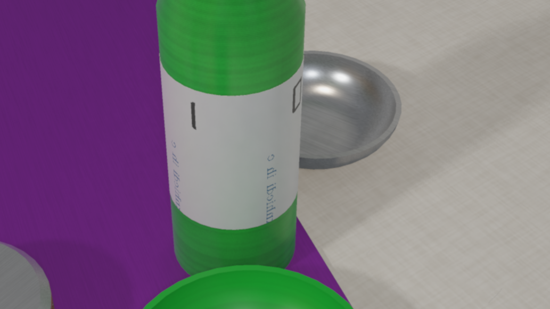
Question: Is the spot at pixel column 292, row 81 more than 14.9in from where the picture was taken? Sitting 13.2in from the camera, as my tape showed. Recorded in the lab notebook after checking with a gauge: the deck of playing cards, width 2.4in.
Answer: No.

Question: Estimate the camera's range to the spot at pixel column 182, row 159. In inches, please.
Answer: 13.9

